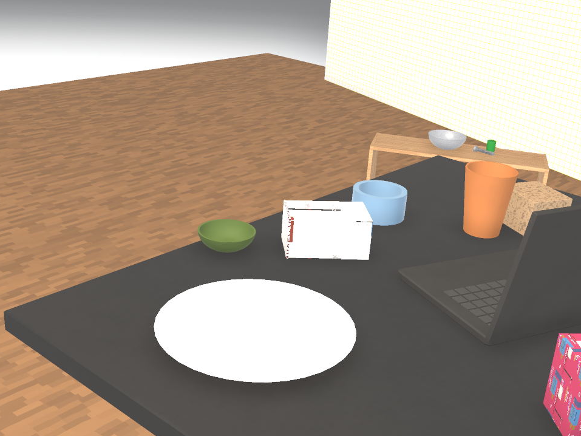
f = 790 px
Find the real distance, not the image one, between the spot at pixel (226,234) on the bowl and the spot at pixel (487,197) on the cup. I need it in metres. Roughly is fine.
0.42 metres.
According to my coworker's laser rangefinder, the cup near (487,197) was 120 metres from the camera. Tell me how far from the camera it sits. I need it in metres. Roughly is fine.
120 metres can't be right. It looks like about 1.27 metres.
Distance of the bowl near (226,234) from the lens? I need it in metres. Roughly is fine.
1.23 metres.
